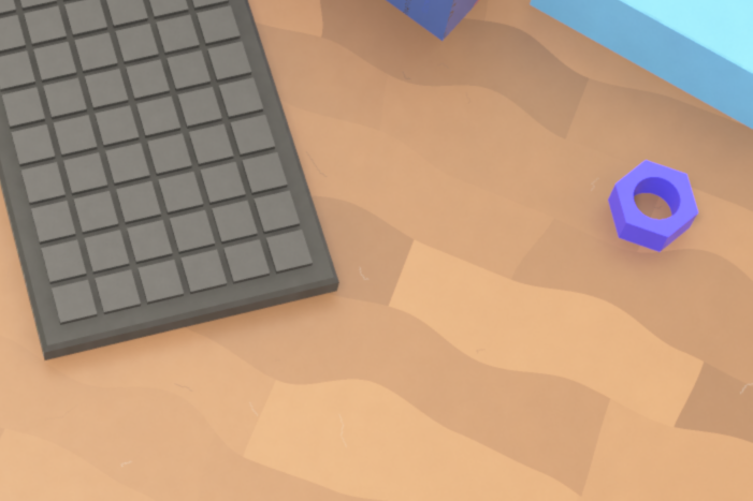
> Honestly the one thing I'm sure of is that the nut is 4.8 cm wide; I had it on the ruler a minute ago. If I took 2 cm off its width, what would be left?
That comes to 2.8 cm.
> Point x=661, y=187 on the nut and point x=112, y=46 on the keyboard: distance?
It comes to 33.5 cm.
